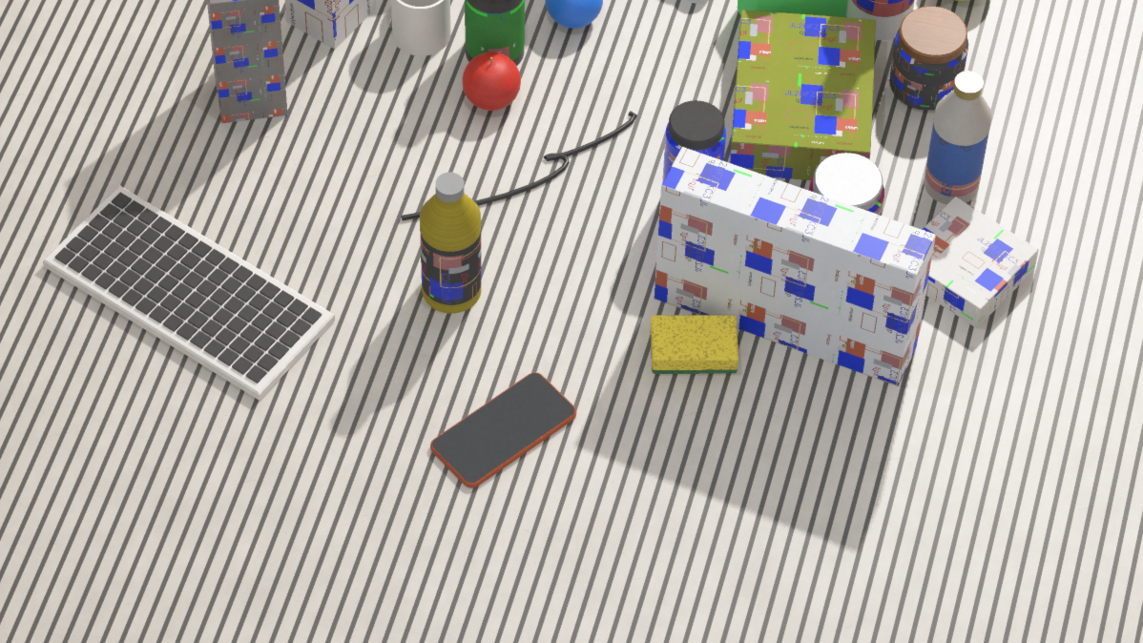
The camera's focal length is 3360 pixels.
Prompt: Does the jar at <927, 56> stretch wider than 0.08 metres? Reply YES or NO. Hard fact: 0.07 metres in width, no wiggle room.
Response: NO

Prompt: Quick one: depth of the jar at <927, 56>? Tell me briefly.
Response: That's 3.25 metres.

